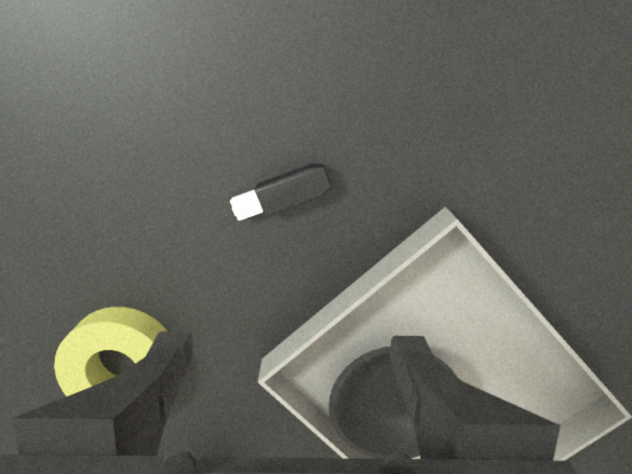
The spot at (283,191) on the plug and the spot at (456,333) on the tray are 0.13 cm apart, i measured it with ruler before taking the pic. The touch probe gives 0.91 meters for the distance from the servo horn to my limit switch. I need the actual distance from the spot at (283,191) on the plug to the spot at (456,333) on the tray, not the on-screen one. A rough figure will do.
That 0.13 cm doesn't fit this picture. I'd estimate 0.13 meters.

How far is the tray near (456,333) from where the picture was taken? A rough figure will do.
About 0.29 meters.

